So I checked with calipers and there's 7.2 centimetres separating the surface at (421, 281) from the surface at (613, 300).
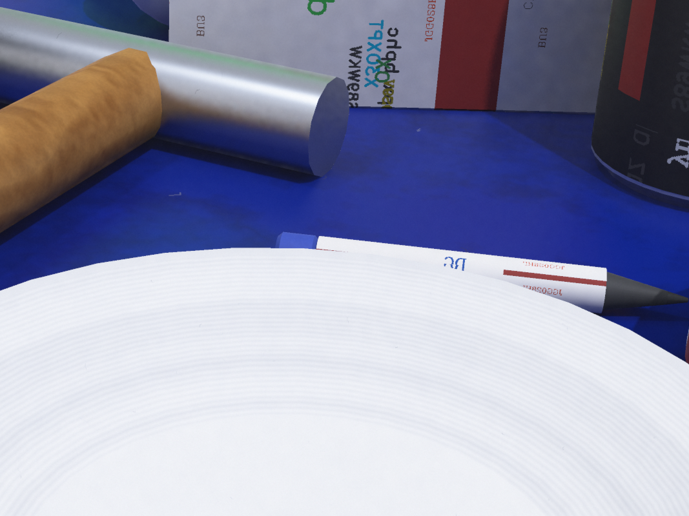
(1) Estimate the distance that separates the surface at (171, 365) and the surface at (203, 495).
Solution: approximately 4.5 centimetres
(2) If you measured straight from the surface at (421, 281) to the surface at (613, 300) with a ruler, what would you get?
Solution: 7.2 centimetres
